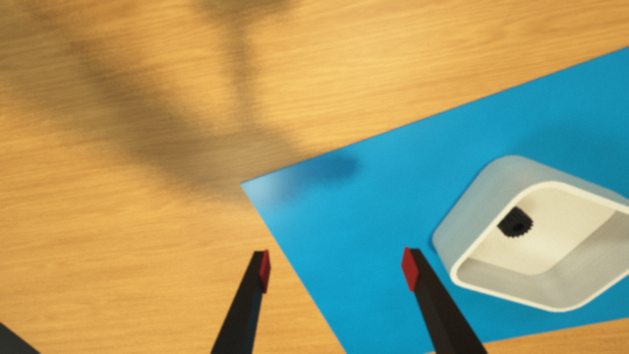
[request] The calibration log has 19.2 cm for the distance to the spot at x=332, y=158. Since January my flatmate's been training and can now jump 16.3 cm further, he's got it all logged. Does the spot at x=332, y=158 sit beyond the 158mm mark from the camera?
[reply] Yes.
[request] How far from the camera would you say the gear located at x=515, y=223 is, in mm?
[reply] 199
